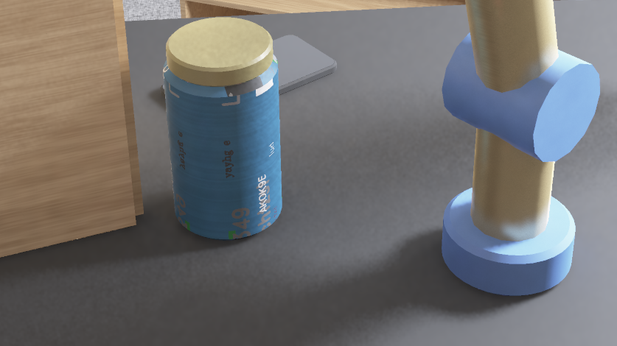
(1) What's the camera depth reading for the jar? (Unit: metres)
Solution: 0.841 metres
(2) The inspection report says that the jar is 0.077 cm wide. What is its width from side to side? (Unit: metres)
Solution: It looks closer to 0.077 metres, so I'd double-check that 0.077 cm.
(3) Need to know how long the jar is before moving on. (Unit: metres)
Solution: 0.158 metres
